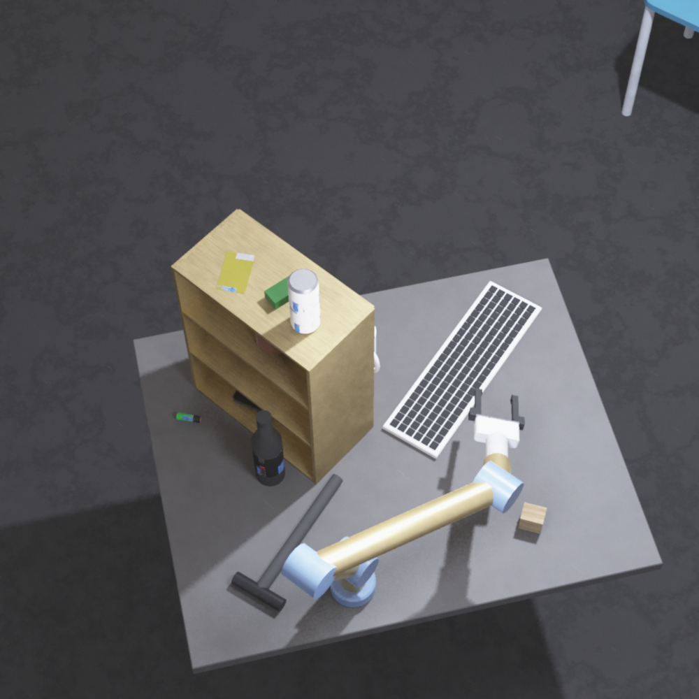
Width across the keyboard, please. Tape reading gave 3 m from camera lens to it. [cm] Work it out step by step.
Depth ≈ 300.0 cm, as given
Edge pixels: (438, 351), (487, 386)
Apparent span = √((487 − 438)² + (386 − 351)²) = 60 px
Focal length ≈ 1450 px
True span = depth × apparent span / focal length = 300.0 × 60 / 1450 = 12.4 cm
